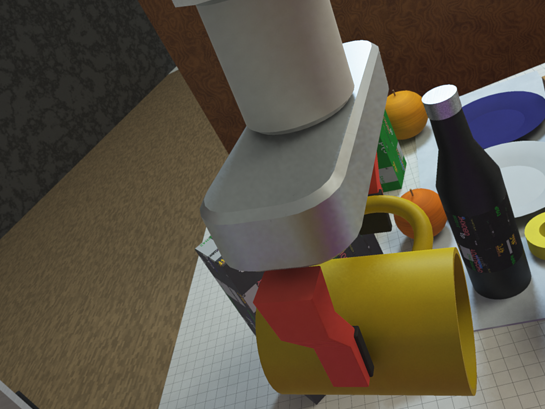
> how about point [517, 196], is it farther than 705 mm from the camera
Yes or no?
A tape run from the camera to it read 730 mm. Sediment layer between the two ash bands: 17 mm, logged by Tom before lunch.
Yes
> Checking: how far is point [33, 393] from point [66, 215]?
1765 mm
